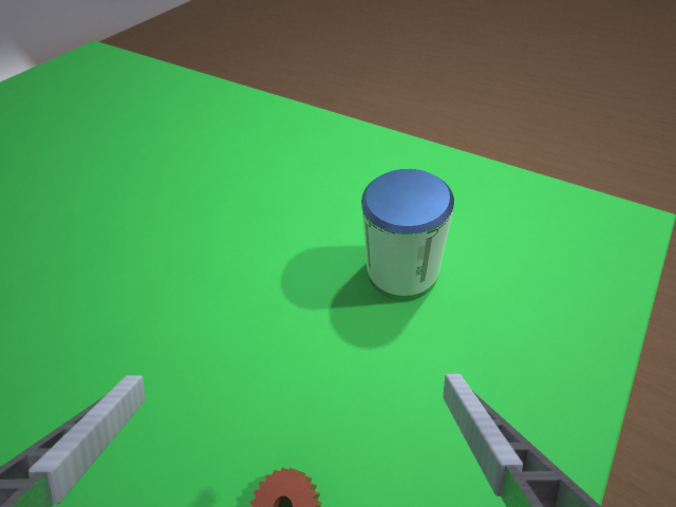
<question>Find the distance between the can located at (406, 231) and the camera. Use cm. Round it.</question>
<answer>Estimated at 25 centimeters.</answer>
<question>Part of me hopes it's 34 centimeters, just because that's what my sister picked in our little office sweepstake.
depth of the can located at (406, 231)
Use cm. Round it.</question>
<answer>I'd say 25 centimeters.</answer>
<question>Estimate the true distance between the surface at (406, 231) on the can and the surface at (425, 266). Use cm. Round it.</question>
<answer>~5 centimeters</answer>
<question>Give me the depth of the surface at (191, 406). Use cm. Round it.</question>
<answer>It's roughly 29 centimeters from the lens.</answer>
